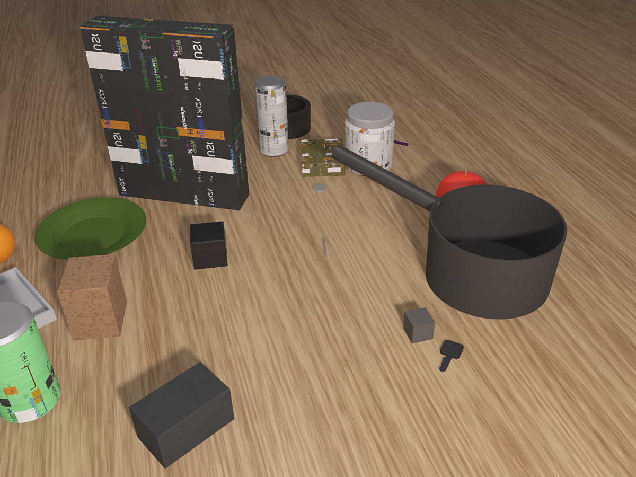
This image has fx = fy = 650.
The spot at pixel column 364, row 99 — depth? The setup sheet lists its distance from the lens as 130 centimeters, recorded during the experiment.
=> 130 centimeters
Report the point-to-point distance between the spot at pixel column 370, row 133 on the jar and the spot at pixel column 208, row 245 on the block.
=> 32.4 centimeters
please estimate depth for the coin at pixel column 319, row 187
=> 103.3 centimeters
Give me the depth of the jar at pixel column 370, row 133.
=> 100.7 centimeters
